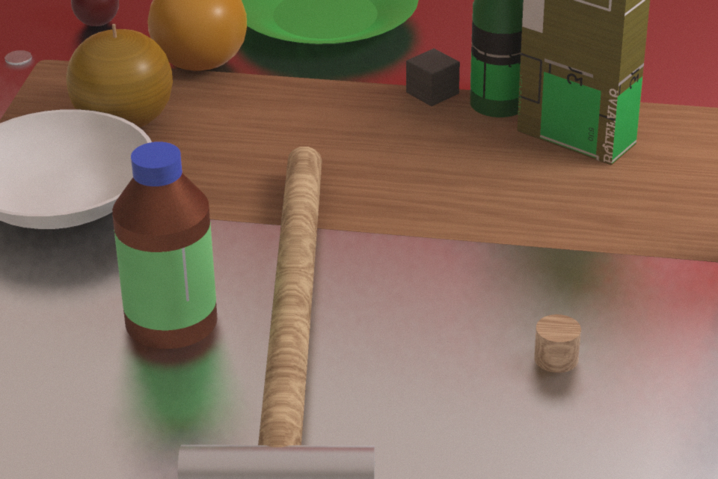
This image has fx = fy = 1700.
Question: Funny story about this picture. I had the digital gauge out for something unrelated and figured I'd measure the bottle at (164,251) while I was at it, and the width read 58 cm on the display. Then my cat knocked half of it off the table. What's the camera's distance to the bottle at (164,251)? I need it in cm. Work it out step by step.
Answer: 58 cm can't be right, so I'll go by the picture.
Actual size ≈ 5.8 cm
Edges: (117, 250), (211, 240)
Size in the image = √((211 - 117)² + (250 - 240)²) = 95 px
Distance = focal length × actual size / size in the image = 1700 × 5.8 / 95 = 103.8 cm
